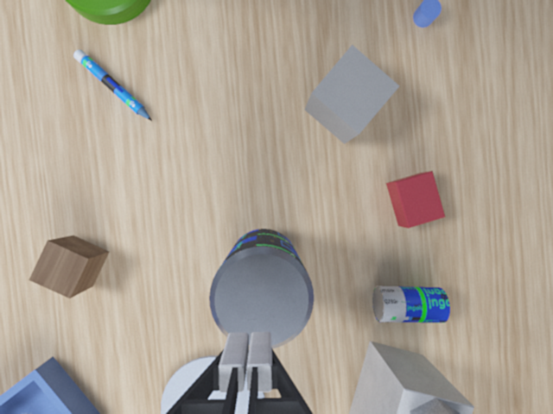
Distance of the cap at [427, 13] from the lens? The distance between the lens and the cap at [427, 13] is 30.4 cm.
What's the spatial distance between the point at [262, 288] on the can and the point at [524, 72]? From the point at [262, 288] on the can to the point at [524, 72] it is 33.9 cm.
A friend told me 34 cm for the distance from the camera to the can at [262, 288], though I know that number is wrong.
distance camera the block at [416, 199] The camera is separated from the block at [416, 199] by 30 cm.
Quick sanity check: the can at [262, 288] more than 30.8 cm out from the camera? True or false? False.
